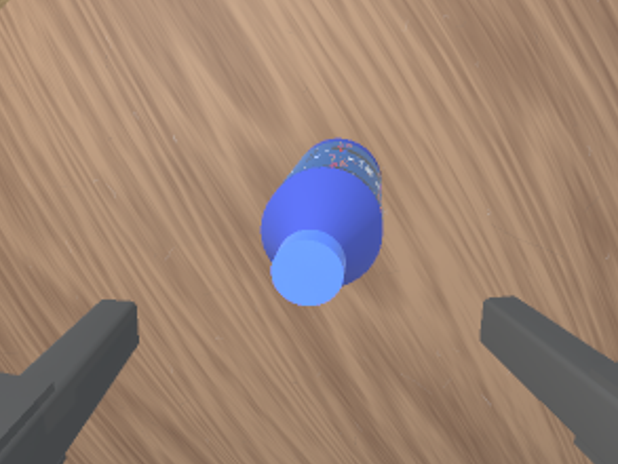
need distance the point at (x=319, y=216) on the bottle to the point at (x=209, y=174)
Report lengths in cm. It comes to 17.2 centimetres.
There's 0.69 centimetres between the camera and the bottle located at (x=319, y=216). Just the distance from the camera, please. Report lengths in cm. Roughly 22.6 centimetres. The 0.69 centimetres figure must have the wrong number or unit.
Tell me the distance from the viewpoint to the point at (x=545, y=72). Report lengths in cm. The camera is 31.8 centimetres from the point at (x=545, y=72).
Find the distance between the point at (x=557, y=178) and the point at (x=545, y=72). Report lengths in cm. Around 7.7 centimetres.
